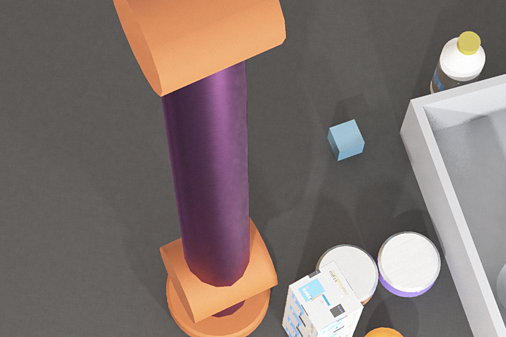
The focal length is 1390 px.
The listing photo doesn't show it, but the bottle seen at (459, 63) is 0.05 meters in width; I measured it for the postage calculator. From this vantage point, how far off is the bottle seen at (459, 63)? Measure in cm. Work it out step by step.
Real span ≈ 5.0 cm (your figure)
Edges: (440, 58), (480, 72)
Apparent span = √((480 − 440)² + (72 − 58)²) = 42 px
Distance from the camera = focal length × real span / apparent span = 1390 × 5.0 / 42 = 165.5 cm
